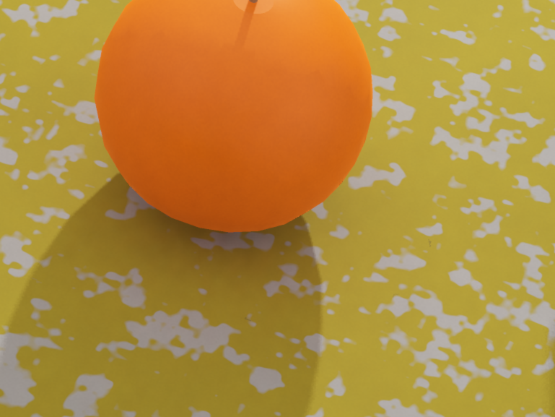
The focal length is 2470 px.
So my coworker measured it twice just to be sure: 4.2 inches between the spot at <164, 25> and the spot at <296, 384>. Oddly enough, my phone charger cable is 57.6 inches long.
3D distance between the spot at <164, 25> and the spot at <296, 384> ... 4.2 inches
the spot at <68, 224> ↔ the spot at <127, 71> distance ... 2.2 inches
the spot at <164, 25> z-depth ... 27 inches
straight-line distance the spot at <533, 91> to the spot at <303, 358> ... 5.7 inches
